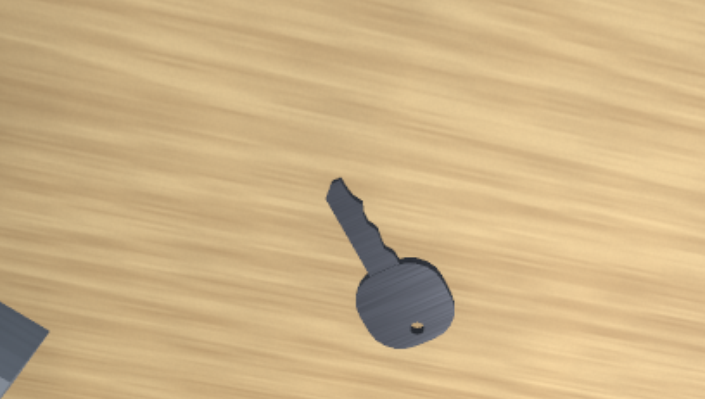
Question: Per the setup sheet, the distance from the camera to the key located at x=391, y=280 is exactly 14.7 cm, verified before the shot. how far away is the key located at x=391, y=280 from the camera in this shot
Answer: 14.7 cm.

